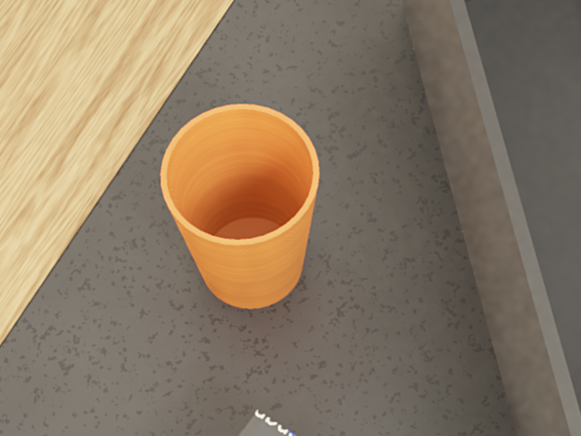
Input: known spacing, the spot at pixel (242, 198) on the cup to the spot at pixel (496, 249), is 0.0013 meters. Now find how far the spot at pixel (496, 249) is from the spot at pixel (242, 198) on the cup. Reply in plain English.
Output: 0.0013 meters can't be right. It looks like about 0.173 meters.
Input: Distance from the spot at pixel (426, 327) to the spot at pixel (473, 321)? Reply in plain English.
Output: approx 0.026 meters
